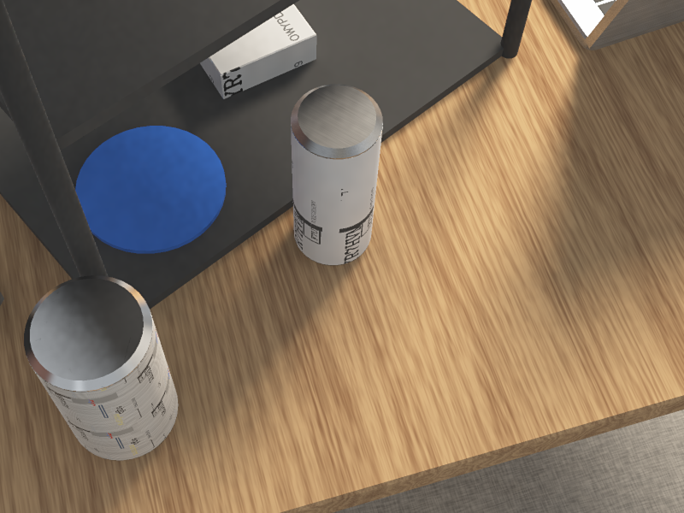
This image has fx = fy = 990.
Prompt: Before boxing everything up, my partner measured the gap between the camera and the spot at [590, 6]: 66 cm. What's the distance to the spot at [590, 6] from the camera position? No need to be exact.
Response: Depth: 66 cm.

